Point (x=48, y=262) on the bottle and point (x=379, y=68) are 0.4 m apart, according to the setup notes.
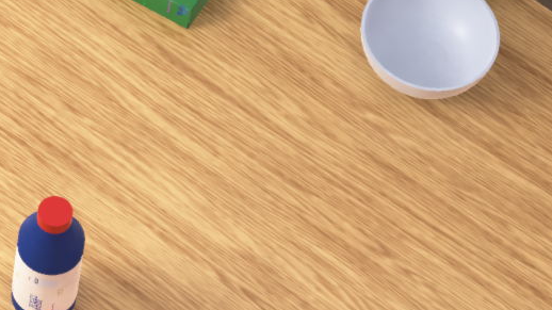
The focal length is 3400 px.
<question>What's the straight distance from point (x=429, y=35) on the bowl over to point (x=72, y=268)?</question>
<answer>0.47 m</answer>
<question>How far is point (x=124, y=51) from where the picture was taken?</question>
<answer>3.15 m</answer>
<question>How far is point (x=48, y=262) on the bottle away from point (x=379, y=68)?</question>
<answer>0.4 m</answer>
